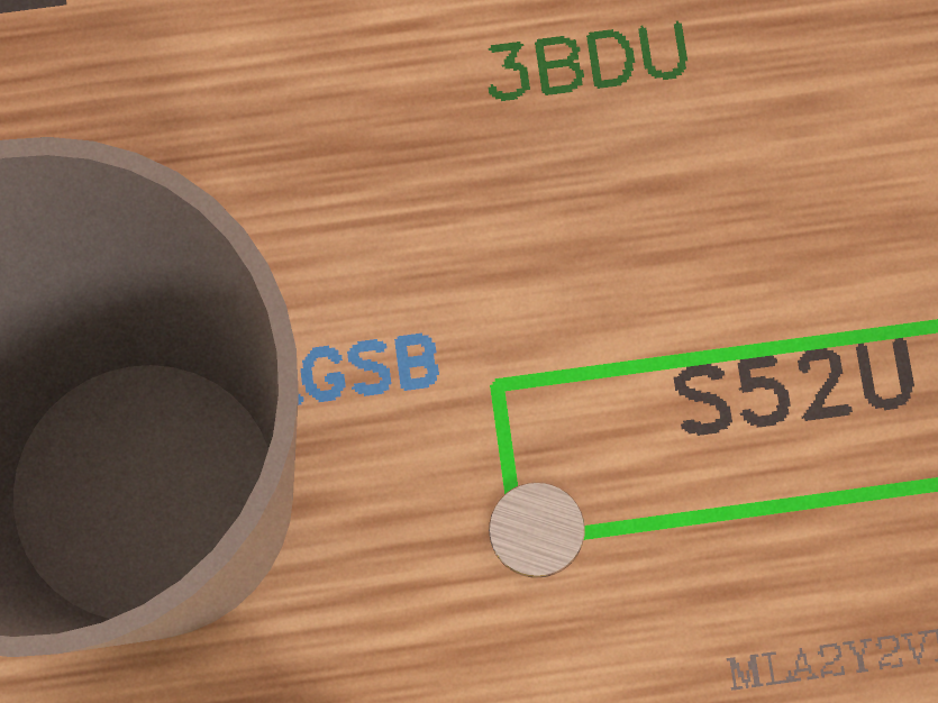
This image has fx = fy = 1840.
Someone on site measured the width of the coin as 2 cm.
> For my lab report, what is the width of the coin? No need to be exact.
2 cm
